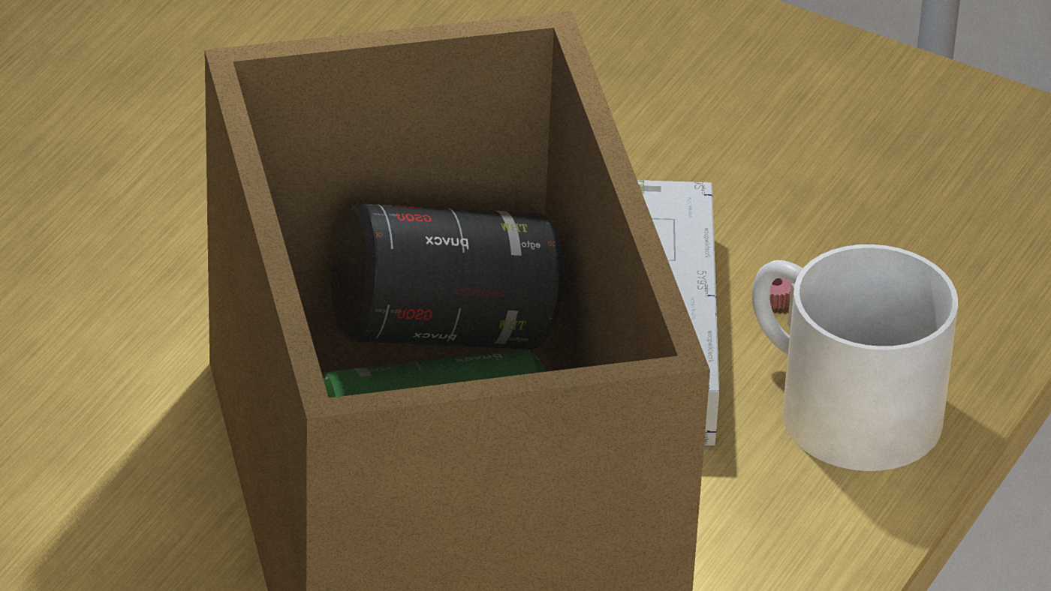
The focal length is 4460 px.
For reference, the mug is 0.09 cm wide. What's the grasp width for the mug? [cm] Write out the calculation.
0.09 cm can't be right, so I'll go by the picture.
Distance from the camera ≈ 243.5 cm
Endpoints: (786, 374), (953, 340)
Apparent span = √((953 - 786)² + (374 - 340)²) = 170 px
True span = distance from the camera × apparent span / focal length = 243.5 × 170 / 4460 = 9.3 cm
